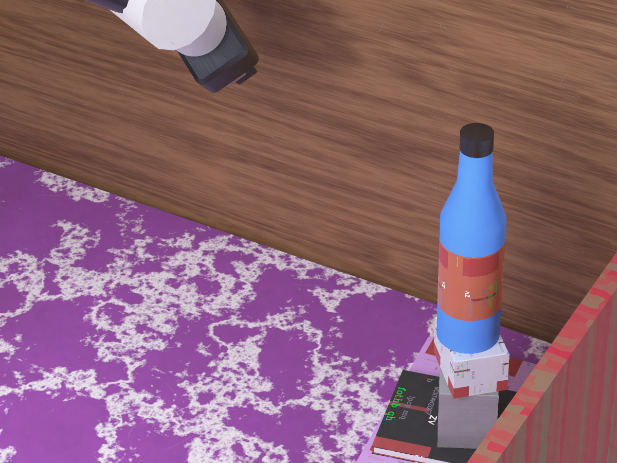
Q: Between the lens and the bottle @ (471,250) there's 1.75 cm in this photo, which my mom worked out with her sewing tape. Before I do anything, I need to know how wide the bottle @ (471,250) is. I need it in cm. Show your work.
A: 1.75 cm can't be right, so I'll go by the picture.
Depth ≈ 174.7 cm
Opposite edges: (439, 237), (505, 239)
Size in the image = √((505 - 439)² + (239 - 237)²) = 66 px
Focal length ≈ 1930 px
Physical size = depth × size in the image / focal length = 174.7 × 66 / 1930 = 6.0 cm
